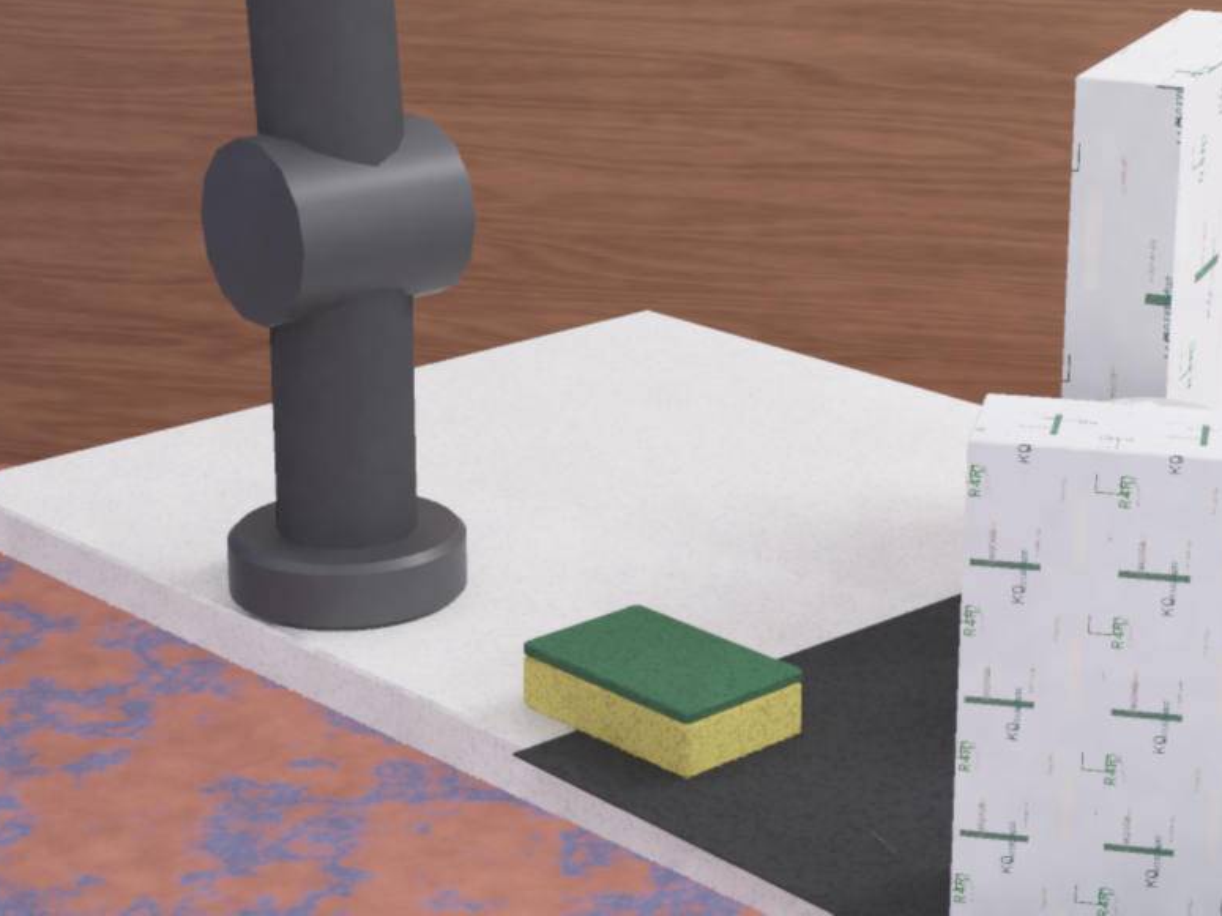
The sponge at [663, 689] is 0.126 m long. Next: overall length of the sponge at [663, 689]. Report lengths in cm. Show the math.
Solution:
Real span = 12.6 cm (your figure)
Answer: 12.6 cm
